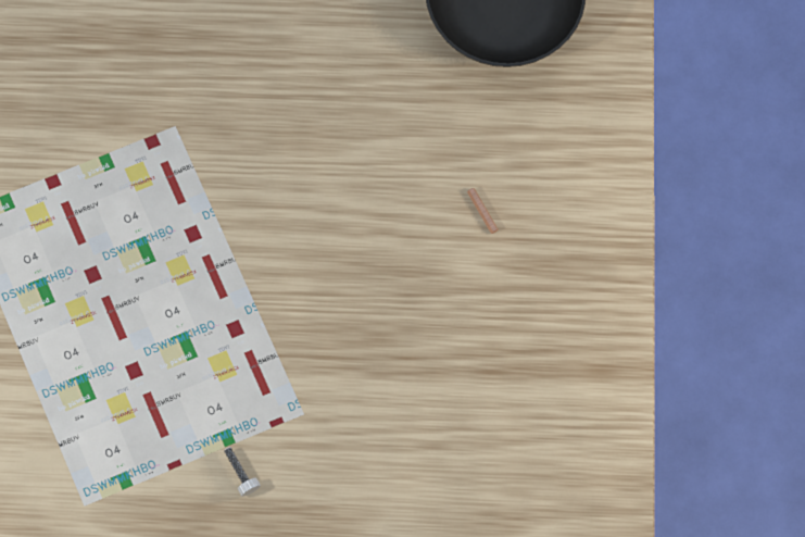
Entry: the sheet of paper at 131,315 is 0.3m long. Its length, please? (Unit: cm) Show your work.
Actual size = 30.0 cm, as given
No estimate is needed, so the answer is 30.0 cm.
